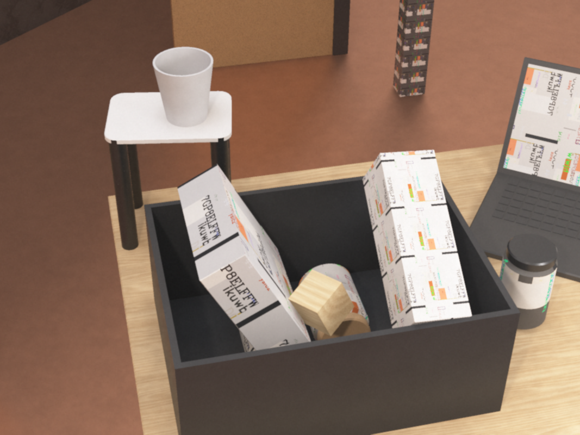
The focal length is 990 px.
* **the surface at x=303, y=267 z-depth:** 1.415 metres
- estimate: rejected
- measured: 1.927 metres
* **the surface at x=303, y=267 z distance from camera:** 1.927 metres
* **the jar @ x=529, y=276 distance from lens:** 1.758 metres
